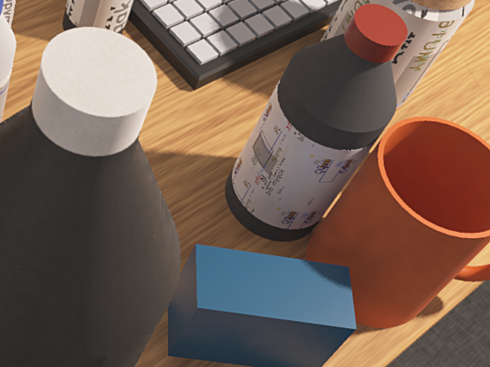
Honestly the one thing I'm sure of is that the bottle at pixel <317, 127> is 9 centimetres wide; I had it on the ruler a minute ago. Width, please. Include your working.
Physical size ≈ 9.0 cm (your figure)
No estimate is needed, so the answer is 9.0 cm.
